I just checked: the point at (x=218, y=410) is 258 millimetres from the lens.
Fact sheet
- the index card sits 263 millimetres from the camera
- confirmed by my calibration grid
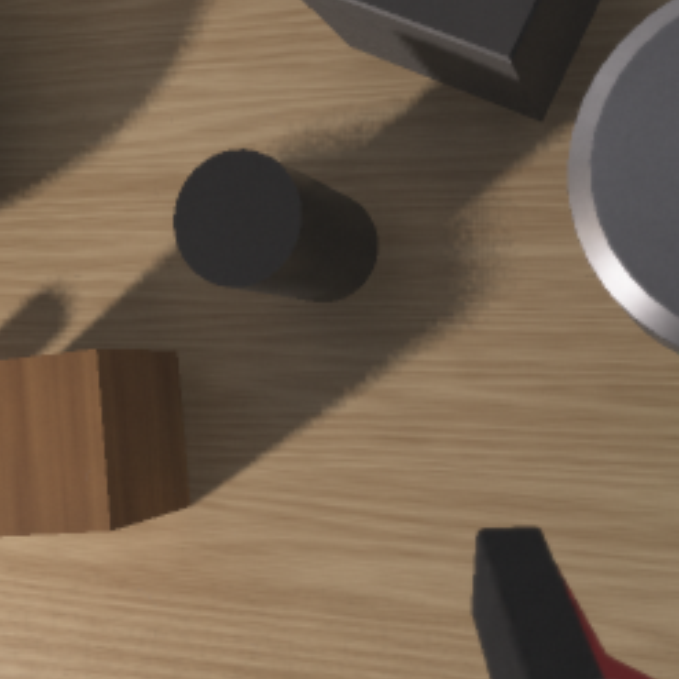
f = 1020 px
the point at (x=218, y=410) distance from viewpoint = 258 millimetres
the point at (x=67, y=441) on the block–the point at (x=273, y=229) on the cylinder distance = 72 millimetres
